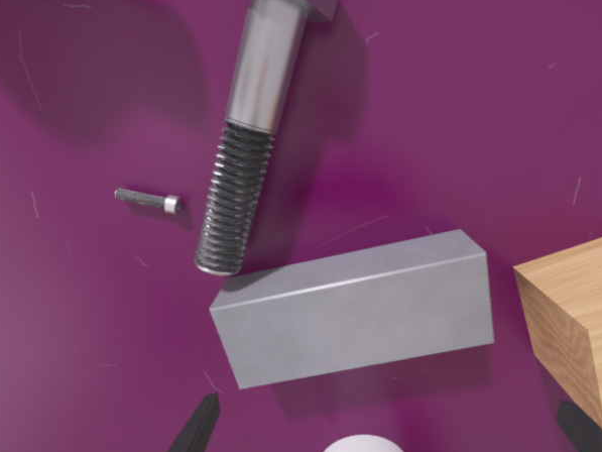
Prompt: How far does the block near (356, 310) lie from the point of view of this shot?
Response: approximately 5.5 in

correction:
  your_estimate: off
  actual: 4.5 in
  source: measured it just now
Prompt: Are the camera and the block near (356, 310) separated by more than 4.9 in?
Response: no

